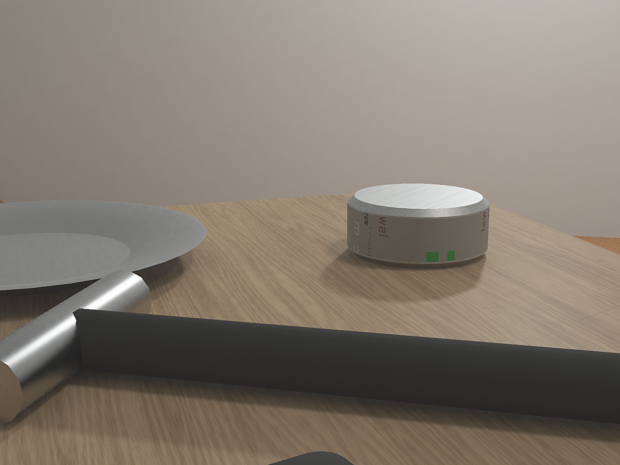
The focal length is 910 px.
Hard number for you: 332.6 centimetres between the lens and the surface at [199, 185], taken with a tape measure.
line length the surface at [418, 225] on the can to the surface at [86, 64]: 305.9 centimetres
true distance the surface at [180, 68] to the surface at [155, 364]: 302.3 centimetres
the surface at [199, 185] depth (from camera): 332.6 centimetres
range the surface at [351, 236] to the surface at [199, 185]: 288.6 centimetres
